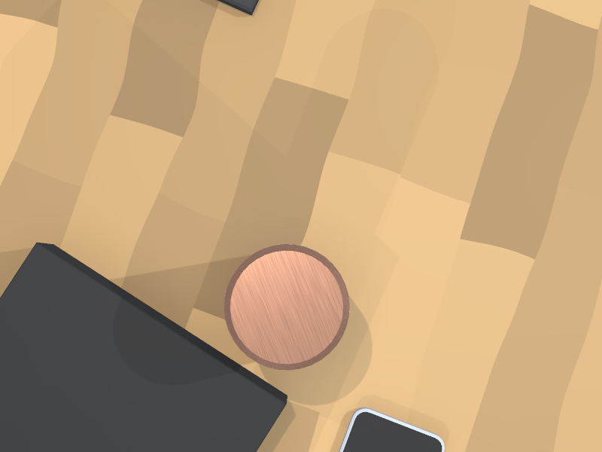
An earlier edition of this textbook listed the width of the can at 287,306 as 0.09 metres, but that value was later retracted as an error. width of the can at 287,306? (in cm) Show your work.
Depth: about 48.1 cm
Opposite edges: (224, 306), (349, 306)
Apparent size = 349 - 224 = 125 px
Focal length: about 820 px
True size = depth * apparent size / focal length = 48.1 * 125 / 820 = 7.3 cm
